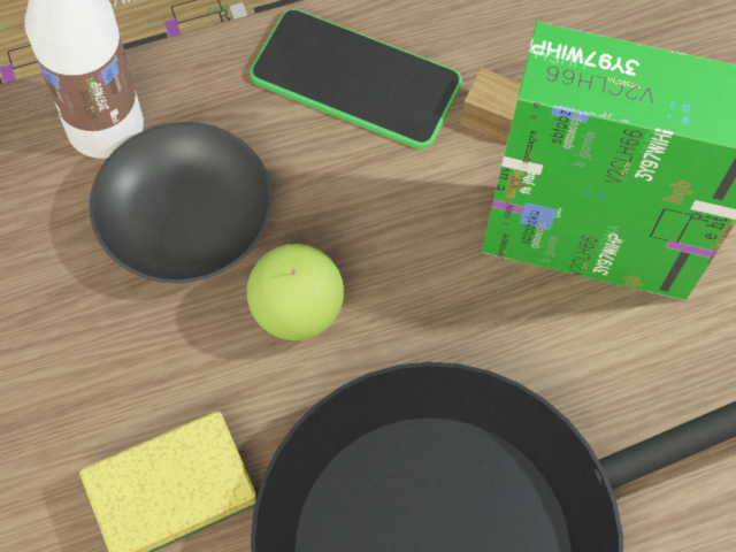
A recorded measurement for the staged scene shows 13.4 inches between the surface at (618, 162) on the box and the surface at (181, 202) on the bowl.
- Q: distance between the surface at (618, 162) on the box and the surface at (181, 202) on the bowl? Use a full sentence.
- In the real scene, the surface at (618, 162) on the box and the surface at (181, 202) on the bowl are separated by 13.4 inches, point to point.
